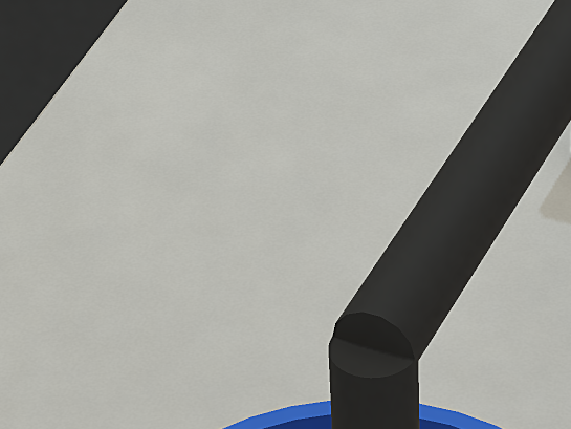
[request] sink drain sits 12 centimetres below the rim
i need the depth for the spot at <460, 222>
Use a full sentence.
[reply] The z-distance from the camera to the spot at <460, 222> is 26 centimetres.
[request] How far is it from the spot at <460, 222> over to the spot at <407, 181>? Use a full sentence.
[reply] The straight-line distance between the spot at <460, 222> and the spot at <407, 181> is 34 centimetres.
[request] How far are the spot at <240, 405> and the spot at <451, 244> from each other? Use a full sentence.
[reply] The segment joining the spot at <240, 405> and the spot at <451, 244> has a length of 29 centimetres.
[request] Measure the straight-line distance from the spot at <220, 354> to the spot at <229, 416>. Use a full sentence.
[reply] Measured in 3D, the distance from the spot at <220, 354> to the spot at <229, 416> is 2 centimetres.
